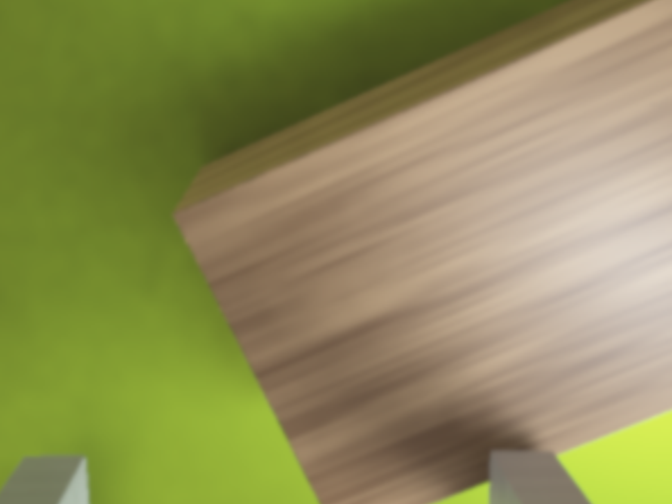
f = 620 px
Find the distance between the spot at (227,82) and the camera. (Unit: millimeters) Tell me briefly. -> Around 115 mm.
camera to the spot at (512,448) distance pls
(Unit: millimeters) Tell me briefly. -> Its depth is about 100 mm.
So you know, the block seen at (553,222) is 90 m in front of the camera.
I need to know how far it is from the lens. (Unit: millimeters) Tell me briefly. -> It looks closer to 90 mm, so I'd double-check that 90 m.
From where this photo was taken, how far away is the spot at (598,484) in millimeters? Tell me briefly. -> Its depth is about 151 mm.
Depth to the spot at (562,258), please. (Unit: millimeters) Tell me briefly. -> It's 92 mm away.
